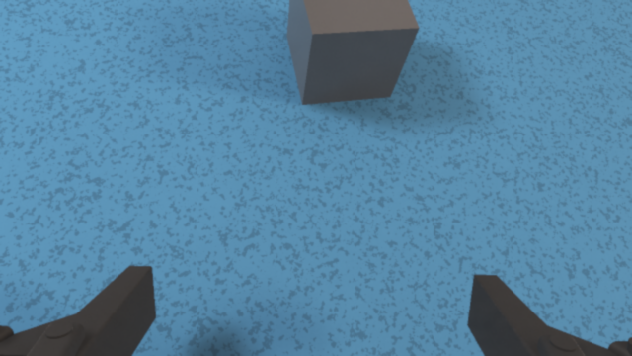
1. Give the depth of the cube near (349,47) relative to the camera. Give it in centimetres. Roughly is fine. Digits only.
15
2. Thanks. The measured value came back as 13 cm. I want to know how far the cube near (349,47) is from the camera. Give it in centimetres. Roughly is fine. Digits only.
13
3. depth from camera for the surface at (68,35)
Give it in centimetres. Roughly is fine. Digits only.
15
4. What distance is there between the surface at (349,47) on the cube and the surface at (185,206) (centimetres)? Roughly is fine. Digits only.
7
